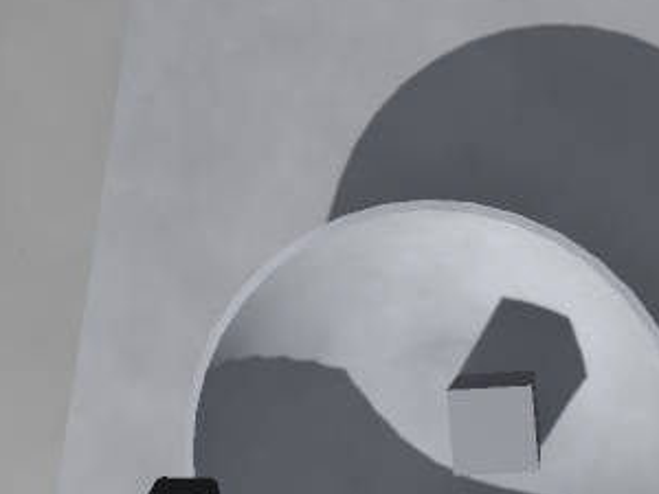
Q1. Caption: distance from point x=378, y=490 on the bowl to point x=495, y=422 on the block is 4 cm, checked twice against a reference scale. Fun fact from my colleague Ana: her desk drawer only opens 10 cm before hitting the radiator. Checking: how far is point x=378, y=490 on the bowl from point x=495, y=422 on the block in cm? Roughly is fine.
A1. It comes to 4 cm.

